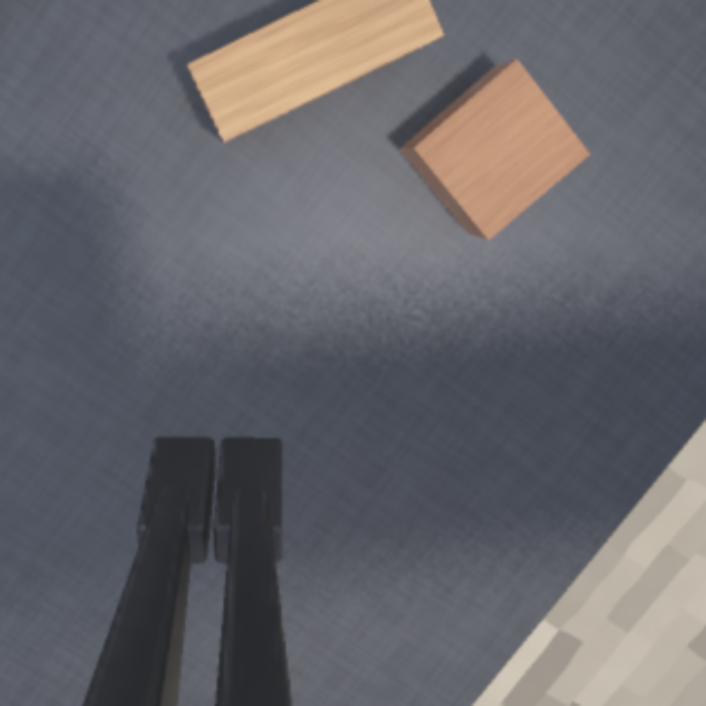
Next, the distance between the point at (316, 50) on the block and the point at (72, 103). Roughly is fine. About 10 centimeters.
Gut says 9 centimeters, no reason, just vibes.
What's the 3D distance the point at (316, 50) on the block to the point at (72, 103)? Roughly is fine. About 10 centimeters.
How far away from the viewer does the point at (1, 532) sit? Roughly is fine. About 37 centimeters.
